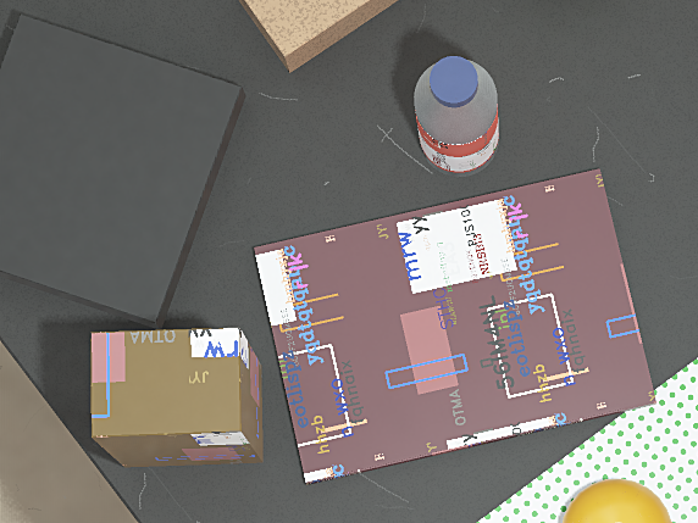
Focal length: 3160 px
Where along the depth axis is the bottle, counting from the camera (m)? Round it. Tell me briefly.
Along the camera's viewing axis, the bottle is 2 m out.

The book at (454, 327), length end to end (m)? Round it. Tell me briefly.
The true length of the book at (454, 327), not its pixel size, is 0.2 m.

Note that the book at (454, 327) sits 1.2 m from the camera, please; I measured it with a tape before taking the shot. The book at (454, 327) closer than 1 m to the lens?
No.

